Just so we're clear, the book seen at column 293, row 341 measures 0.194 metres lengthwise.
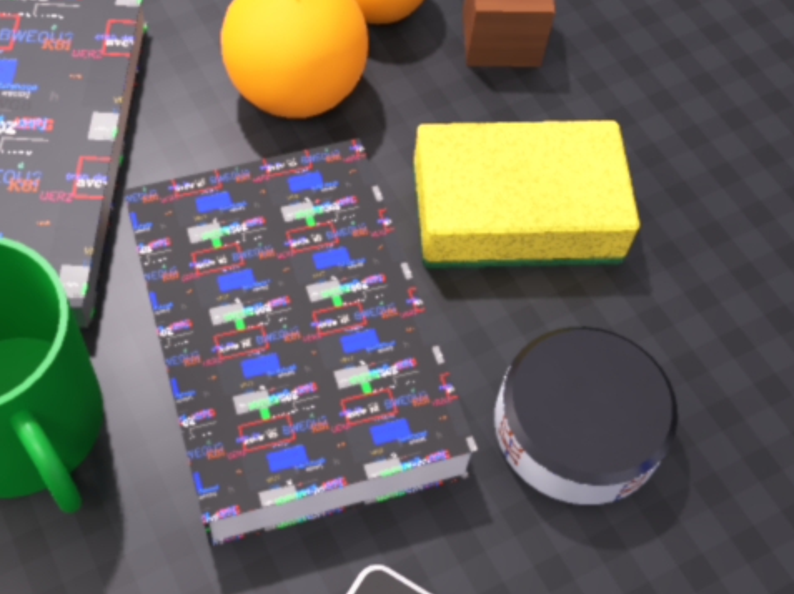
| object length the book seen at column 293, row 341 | 0.194 metres |
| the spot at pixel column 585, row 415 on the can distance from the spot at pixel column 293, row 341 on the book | 0.145 metres |
